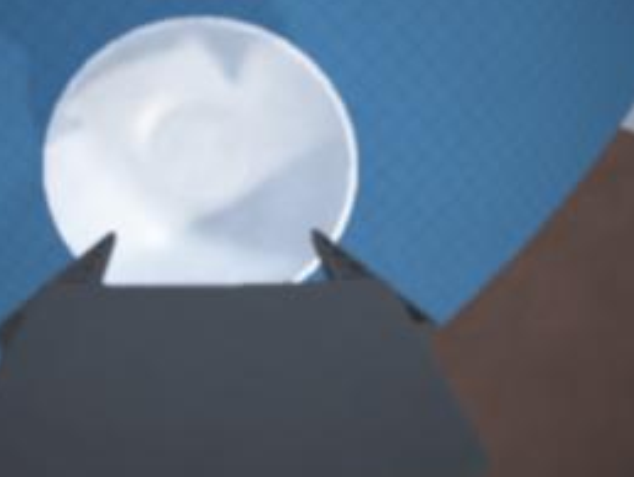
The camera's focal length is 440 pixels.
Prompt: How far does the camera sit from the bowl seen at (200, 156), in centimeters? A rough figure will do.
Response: 25

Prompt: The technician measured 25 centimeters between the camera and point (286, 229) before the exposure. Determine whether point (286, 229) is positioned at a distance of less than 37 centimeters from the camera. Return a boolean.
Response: true

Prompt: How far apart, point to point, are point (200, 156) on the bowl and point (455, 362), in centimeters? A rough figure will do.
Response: 53

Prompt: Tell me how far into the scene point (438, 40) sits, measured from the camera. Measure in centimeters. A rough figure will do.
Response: 25

